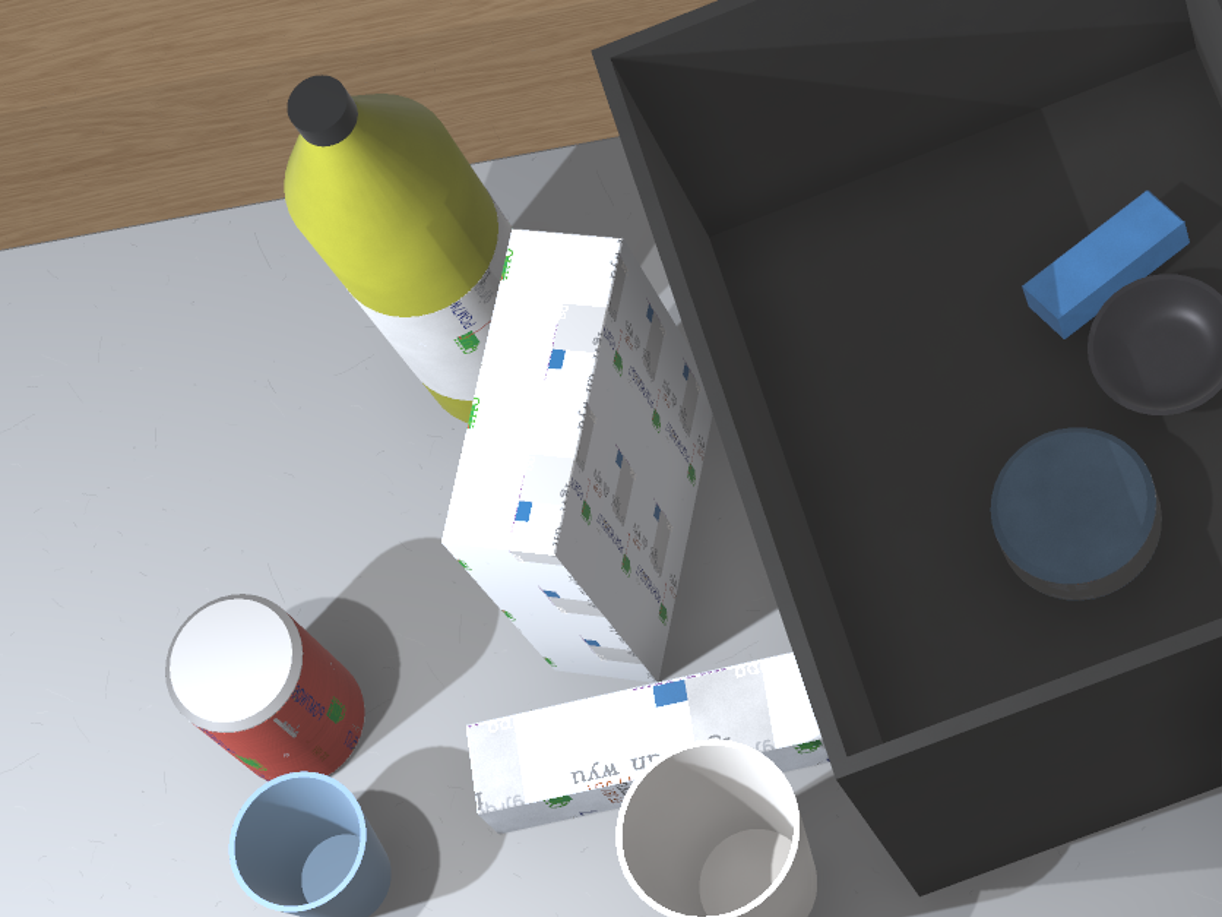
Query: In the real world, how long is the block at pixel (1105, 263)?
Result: Approx. 9 cm
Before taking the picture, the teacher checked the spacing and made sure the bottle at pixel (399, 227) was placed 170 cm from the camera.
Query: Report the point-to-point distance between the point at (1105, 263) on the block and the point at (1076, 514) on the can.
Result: Approx. 14 cm
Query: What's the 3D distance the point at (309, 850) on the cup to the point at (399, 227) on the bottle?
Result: Approx. 35 cm
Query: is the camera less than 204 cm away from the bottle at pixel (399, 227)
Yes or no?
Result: Yes
